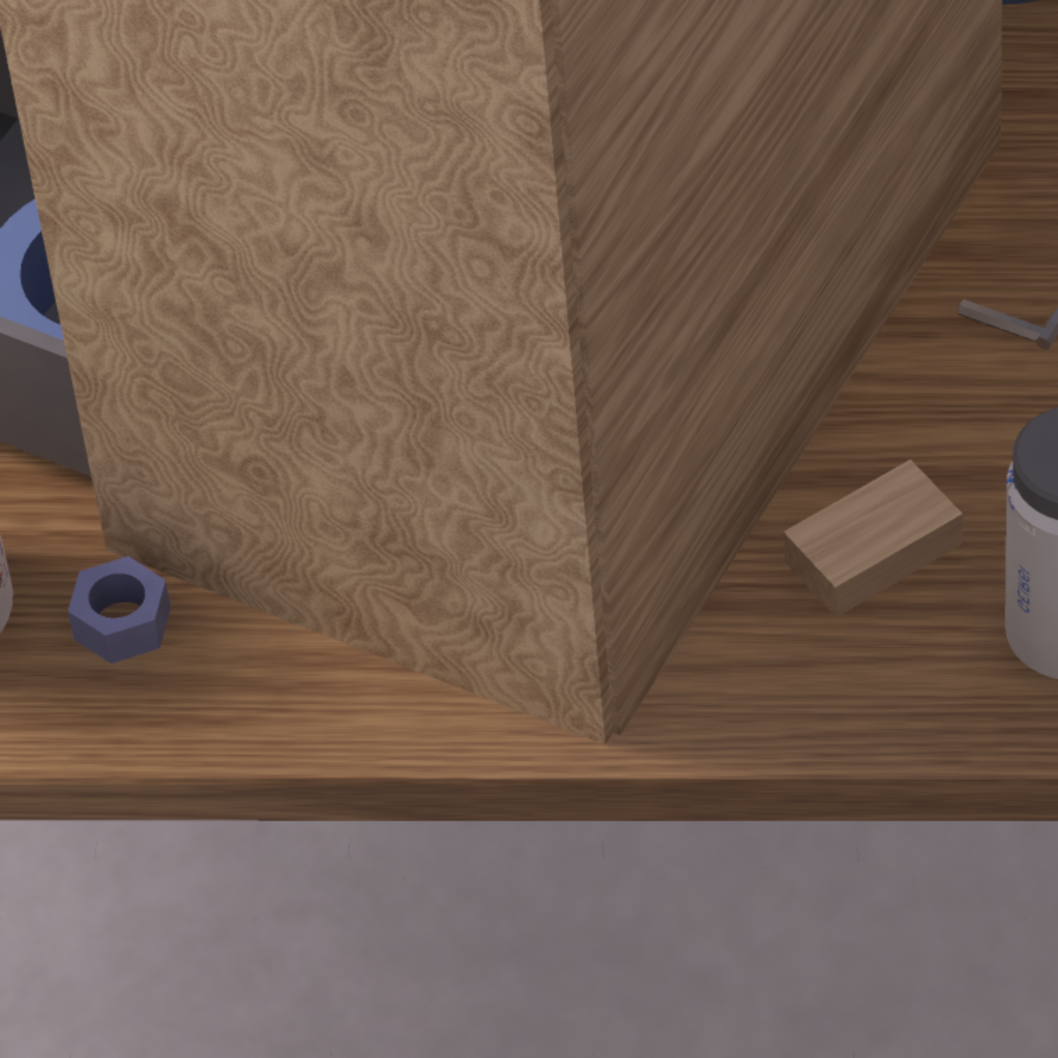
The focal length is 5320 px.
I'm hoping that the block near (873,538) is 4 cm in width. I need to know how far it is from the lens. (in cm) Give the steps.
Real size ~ 4.4 cm
Opposite edges: (849, 495), (898, 581)
Apparent size = sqrt((898 - 849)**2 + (581 - 495)**2) = 99 px
Distance from the camera = focal length * real size / apparent size = 5320 * 4.4 / 99 = 236.4 cm
